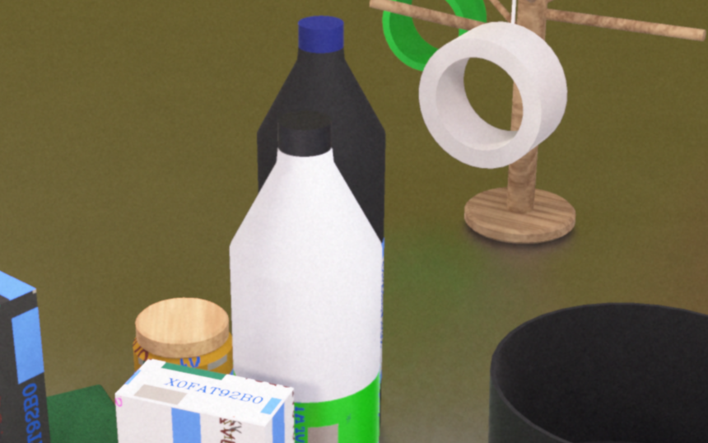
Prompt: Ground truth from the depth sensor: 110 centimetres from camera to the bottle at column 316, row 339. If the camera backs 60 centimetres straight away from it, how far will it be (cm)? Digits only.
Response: 170

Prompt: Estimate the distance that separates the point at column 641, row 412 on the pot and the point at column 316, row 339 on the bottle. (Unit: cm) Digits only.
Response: 44.5

